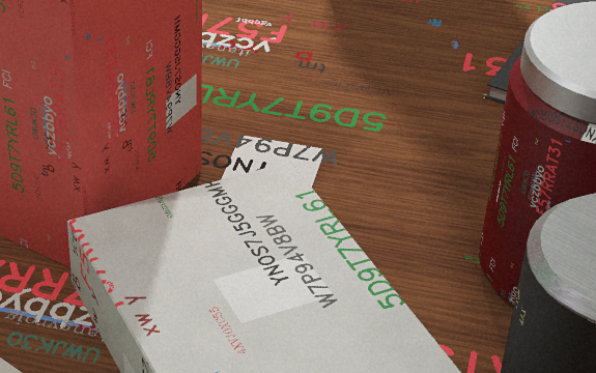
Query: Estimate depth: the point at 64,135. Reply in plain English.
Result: Depth: 22.5 inches.
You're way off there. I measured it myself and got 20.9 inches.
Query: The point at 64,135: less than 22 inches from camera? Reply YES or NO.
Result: YES.
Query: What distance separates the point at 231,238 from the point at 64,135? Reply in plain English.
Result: 3.1 inches
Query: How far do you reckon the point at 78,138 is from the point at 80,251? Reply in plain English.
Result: Straight line: 1.8 inches.
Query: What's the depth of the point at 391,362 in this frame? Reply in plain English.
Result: Depth: 19.4 inches.
